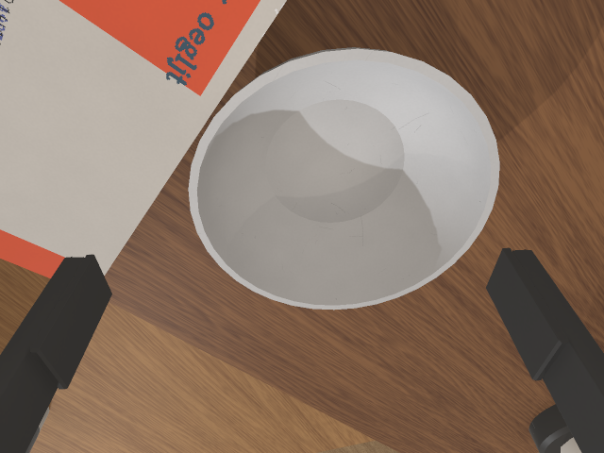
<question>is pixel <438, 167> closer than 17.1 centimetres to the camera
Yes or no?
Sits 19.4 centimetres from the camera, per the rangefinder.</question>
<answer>no</answer>
